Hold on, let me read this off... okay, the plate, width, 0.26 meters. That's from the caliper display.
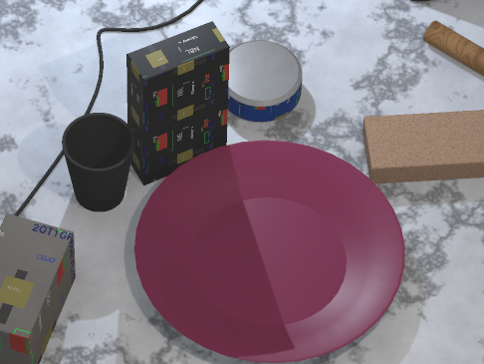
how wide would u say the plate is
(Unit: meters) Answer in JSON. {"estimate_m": 0.26}
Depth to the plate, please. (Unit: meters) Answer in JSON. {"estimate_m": 2.77}
